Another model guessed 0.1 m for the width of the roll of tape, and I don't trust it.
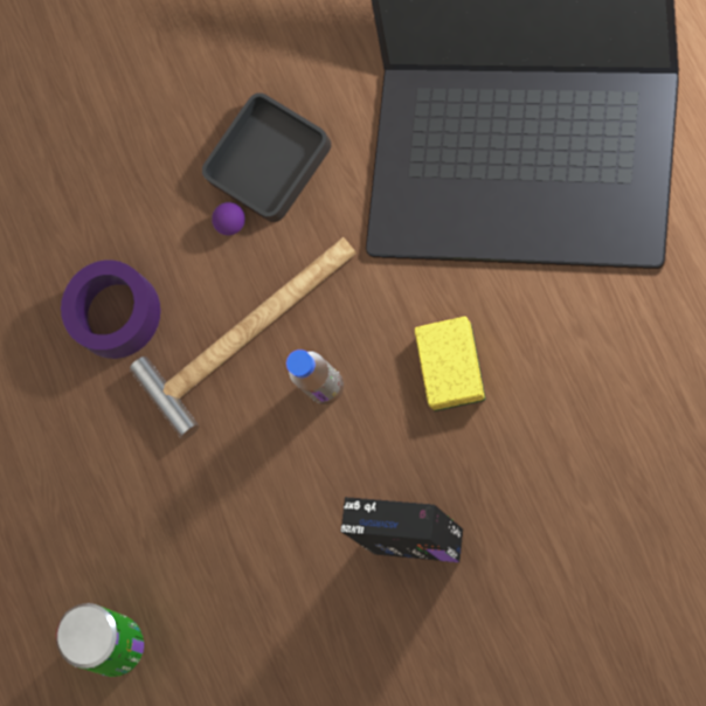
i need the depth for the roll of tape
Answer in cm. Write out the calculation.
True size ≈ 12.0 cm
Edge pixels: (70, 282), (151, 336)
Size in the image = √((151 - 70)² + (336 - 282)²) = 97 px
Focal length ≈ 2370 px
Depth = focal length × true size / size in the image = 2370 × 12.0 / 97 = 293.2 cm
